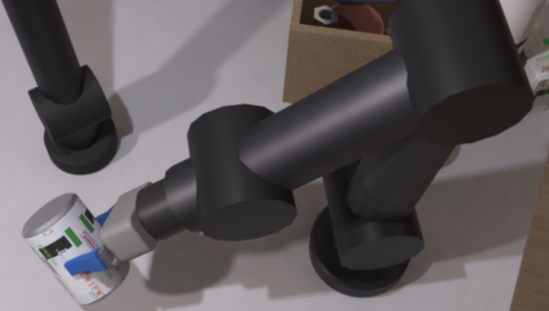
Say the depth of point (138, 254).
The camera is 35 in from point (138, 254).

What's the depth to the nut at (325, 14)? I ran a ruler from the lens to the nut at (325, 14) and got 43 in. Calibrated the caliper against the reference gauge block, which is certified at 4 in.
That's given as 43 in.

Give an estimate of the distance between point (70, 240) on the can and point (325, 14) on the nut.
I get 18 in.

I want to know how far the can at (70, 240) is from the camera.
Depth: 34 in.

